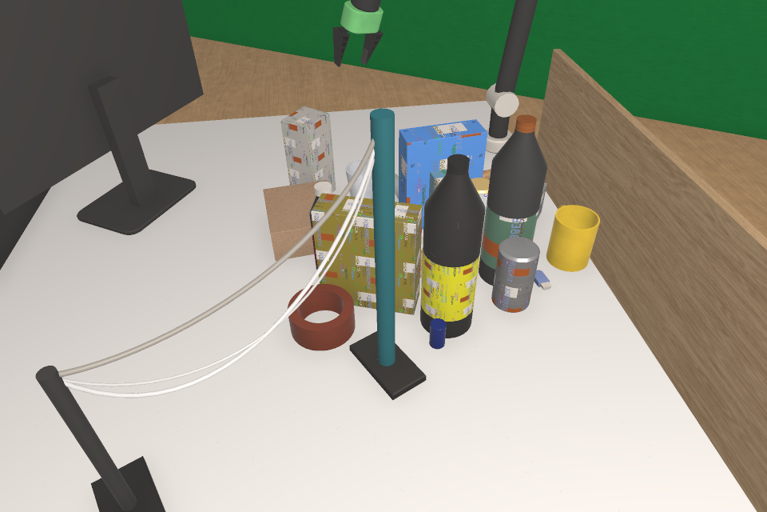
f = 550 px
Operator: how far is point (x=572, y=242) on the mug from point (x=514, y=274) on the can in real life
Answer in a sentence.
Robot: It's about 16.9 cm.
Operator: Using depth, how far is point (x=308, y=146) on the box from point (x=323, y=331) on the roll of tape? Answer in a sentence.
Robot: I get 43 cm.
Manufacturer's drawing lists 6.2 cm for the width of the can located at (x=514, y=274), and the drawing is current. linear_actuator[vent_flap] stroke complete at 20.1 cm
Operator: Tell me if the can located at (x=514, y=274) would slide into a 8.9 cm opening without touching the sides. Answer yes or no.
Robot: Yes
